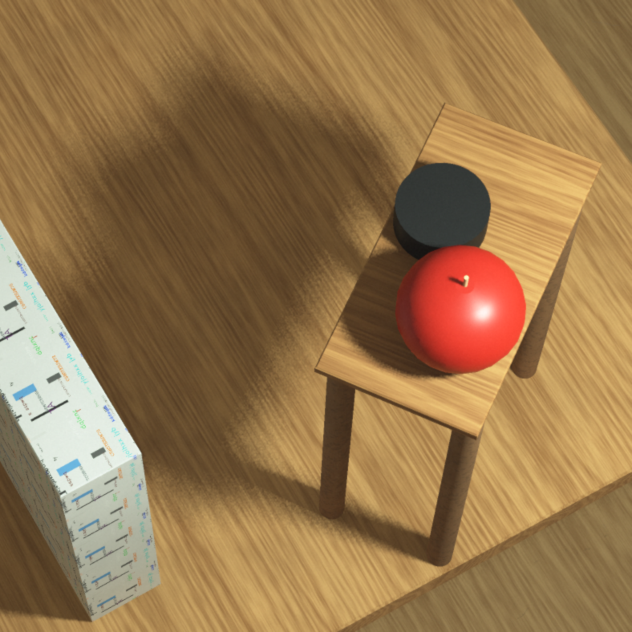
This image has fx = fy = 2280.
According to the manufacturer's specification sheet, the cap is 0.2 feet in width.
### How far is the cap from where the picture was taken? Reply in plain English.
That's 4.6 feet.

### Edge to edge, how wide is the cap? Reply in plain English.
You said it's 0.2 feet.

